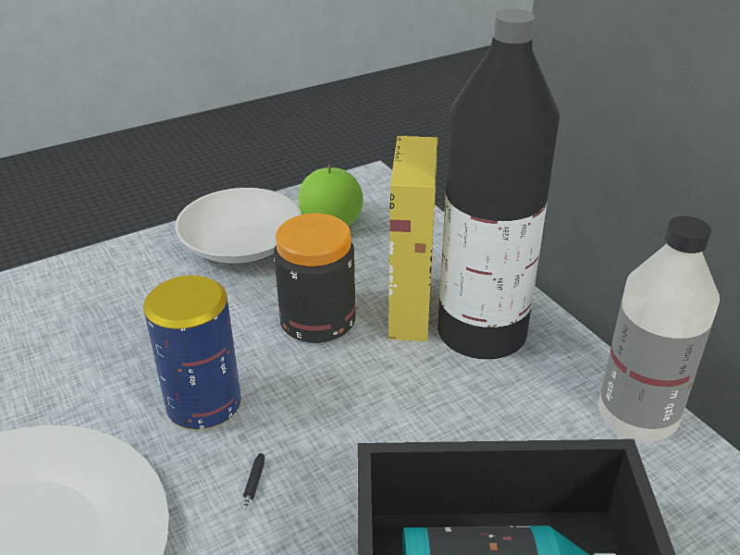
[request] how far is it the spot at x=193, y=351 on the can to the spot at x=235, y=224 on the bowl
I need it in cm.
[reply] 33 cm
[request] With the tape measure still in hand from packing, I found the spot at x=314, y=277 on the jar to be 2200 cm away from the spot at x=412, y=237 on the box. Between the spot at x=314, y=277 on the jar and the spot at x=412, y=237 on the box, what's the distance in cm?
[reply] It looks closer to 9.5 cm, so I'd double-check that 2200 cm.
